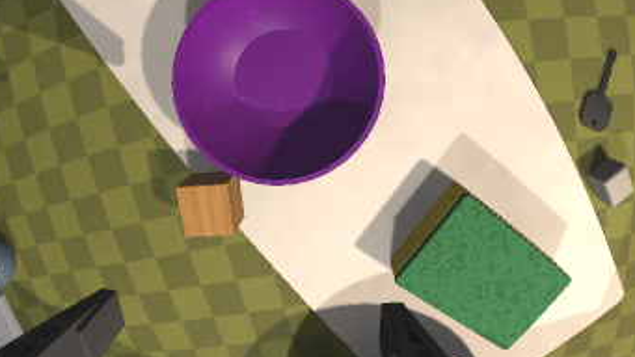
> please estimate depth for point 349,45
0.21 m
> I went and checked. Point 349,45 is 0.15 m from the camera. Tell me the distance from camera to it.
0.15 m
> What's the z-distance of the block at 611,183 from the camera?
0.156 m
